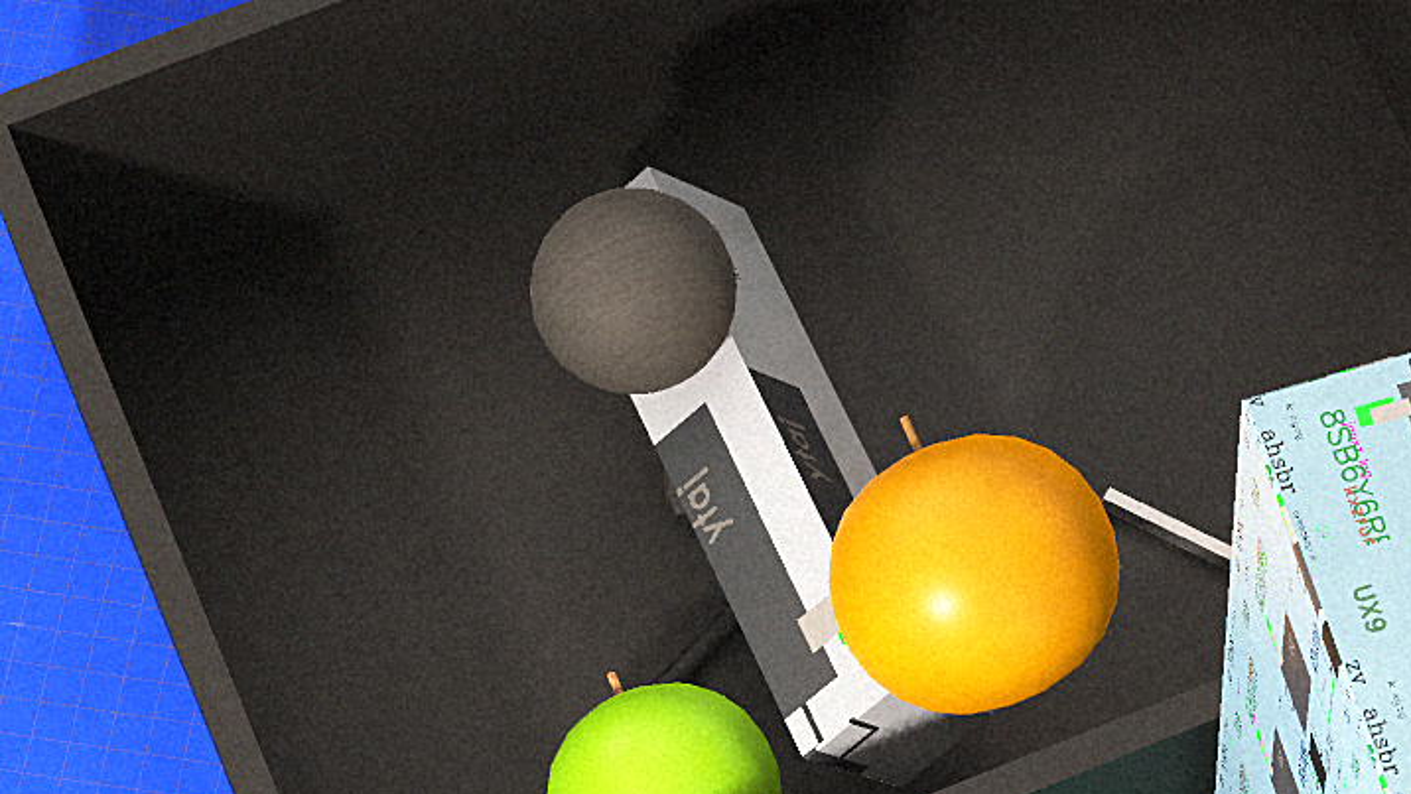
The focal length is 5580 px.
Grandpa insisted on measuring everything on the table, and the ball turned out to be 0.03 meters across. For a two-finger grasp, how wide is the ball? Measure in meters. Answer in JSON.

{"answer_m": 0.03}

